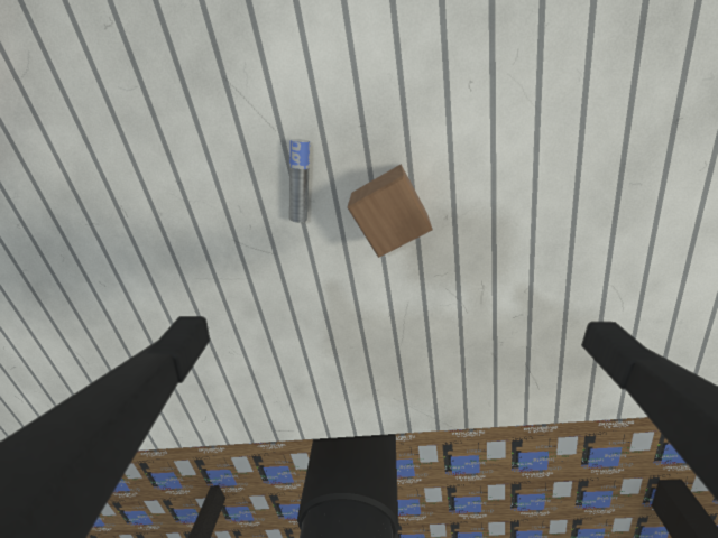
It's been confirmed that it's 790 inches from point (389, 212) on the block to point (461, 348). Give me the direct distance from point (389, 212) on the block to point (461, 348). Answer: That 790 inches doesn't fit this picture. I'd estimate 4.8 inches.
